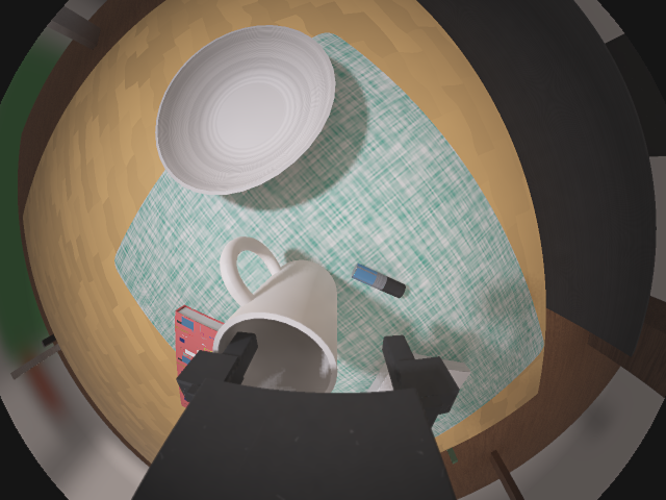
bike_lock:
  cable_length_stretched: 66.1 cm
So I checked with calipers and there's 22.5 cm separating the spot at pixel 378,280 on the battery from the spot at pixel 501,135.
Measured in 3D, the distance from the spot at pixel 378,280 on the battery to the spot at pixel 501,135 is 22.5 cm.
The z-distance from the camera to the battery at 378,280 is 20.3 cm.
